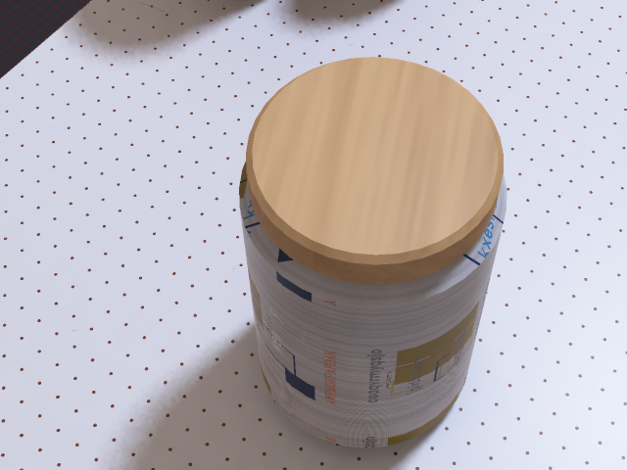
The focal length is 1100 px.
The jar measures 7.6 cm across.
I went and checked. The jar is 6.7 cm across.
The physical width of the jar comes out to 6.7 cm.
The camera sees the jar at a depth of 26.7 cm.
